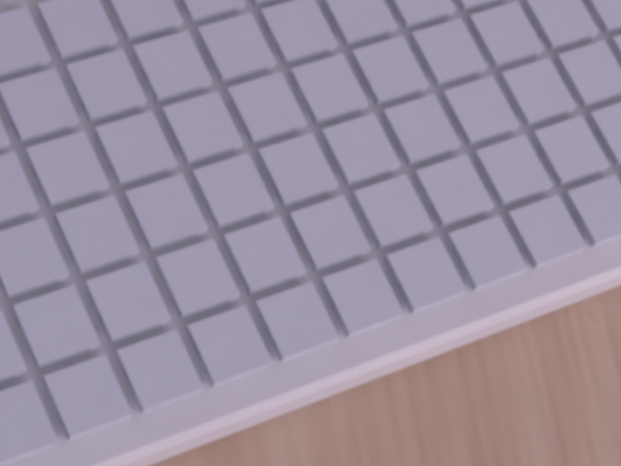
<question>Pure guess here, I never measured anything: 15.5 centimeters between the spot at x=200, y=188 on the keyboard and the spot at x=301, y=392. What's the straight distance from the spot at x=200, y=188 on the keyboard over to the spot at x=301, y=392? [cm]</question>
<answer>5.8</answer>
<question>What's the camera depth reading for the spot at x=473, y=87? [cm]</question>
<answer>50.6</answer>
